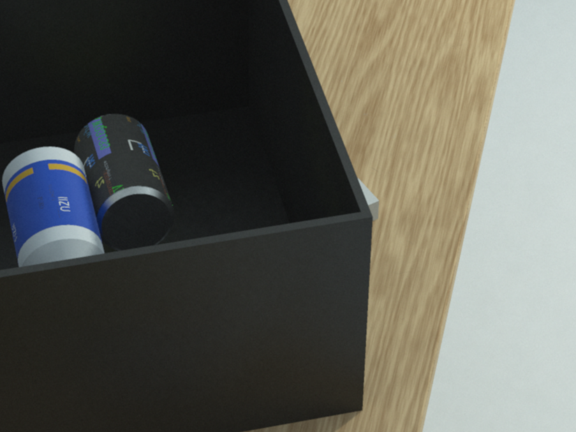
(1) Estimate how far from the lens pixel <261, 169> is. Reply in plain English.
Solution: Depth: 1.79 m.
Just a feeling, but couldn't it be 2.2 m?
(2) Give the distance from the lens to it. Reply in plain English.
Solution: Roughly 1.79 m.
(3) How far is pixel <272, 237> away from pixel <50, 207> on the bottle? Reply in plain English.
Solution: 0.22 m
